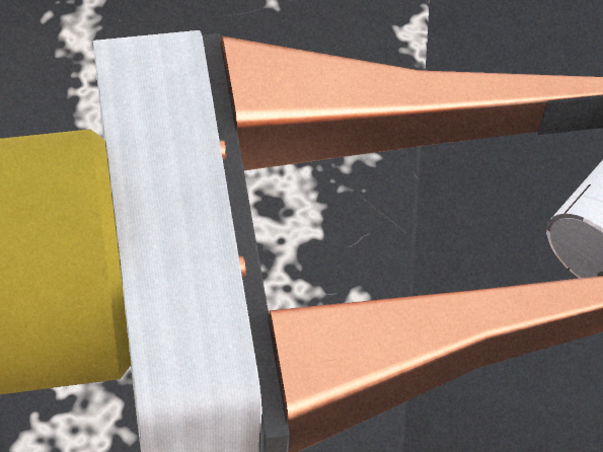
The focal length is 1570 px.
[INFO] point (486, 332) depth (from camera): 37.7 cm
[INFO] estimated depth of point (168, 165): 38.4 cm
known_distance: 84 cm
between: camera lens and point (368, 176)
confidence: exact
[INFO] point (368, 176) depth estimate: 84 cm
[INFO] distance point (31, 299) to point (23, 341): 1.1 cm
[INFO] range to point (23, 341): 37.4 cm
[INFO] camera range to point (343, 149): 43 cm
